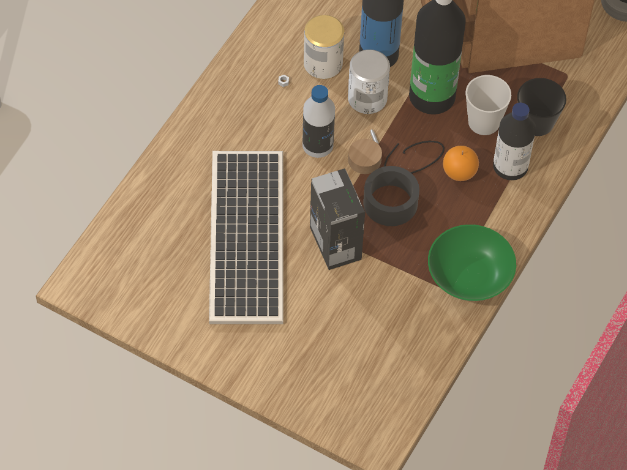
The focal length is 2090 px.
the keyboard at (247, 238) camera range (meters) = 3.74
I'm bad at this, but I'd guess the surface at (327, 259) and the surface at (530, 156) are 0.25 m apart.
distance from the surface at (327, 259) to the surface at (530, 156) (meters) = 0.43
